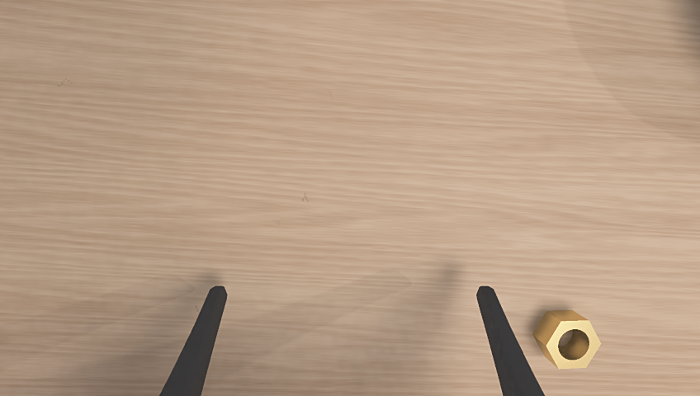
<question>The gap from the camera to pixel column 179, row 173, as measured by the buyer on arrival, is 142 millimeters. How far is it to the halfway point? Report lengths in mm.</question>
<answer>71</answer>
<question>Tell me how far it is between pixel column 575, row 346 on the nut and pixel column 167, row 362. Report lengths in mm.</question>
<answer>162</answer>
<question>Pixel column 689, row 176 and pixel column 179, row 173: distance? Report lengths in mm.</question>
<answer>201</answer>
